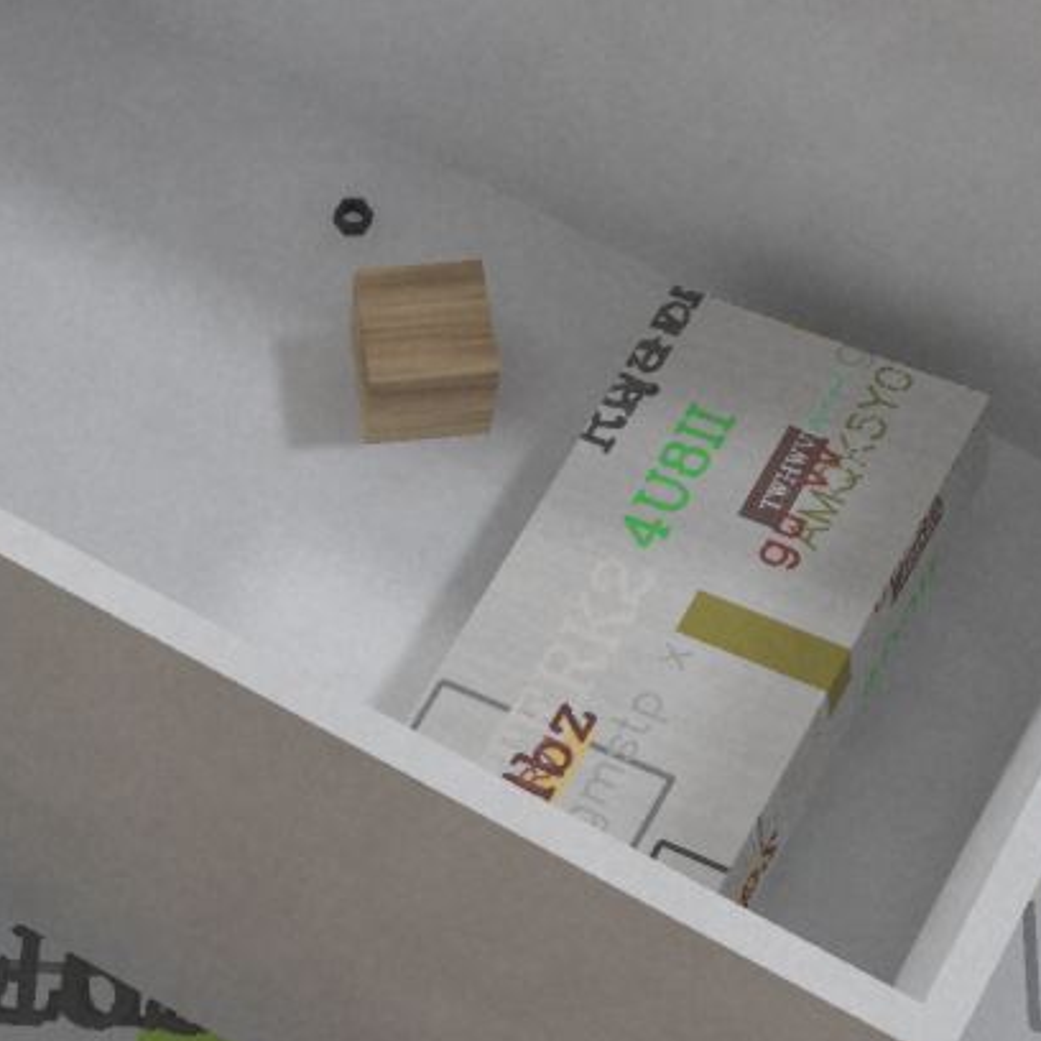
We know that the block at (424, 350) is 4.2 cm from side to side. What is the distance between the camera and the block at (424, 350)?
approximately 91.6 cm

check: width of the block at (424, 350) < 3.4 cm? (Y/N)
N

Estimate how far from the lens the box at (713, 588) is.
approximately 86.9 cm

